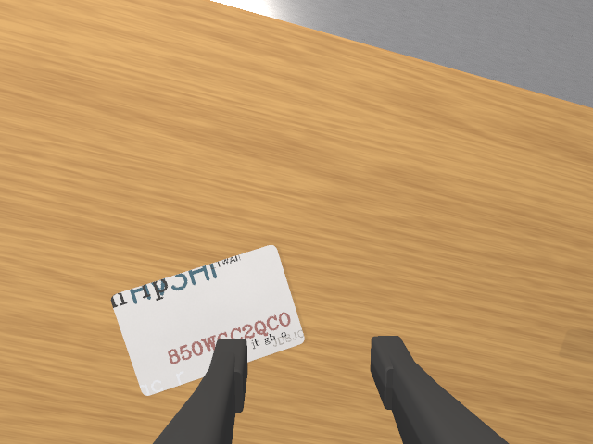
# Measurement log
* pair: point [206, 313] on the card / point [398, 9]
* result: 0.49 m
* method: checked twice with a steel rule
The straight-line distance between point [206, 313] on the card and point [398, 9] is 0.49 m.
